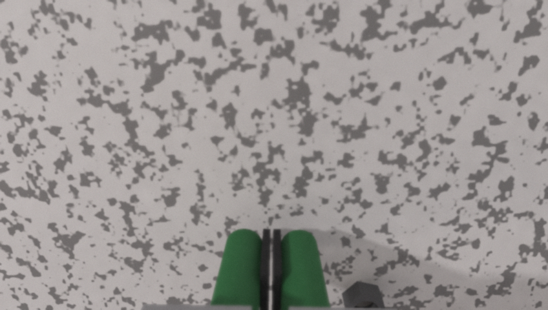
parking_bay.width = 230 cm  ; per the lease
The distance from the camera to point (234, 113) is 10.3 cm.
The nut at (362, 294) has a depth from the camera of 11.4 cm.
